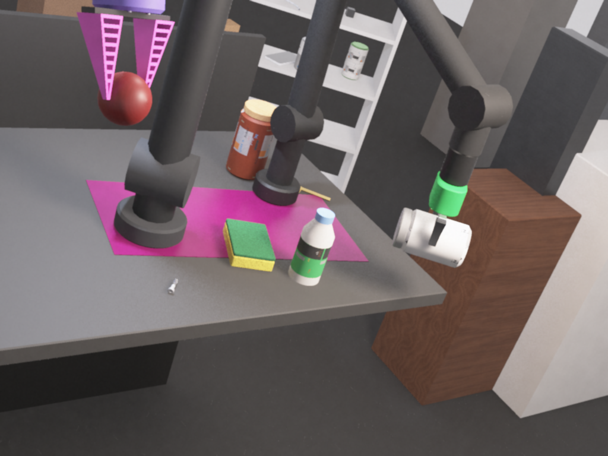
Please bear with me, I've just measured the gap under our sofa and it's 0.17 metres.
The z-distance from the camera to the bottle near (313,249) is 1.43 metres.
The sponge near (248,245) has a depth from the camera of 1.47 metres.
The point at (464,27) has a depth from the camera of 4.54 metres.
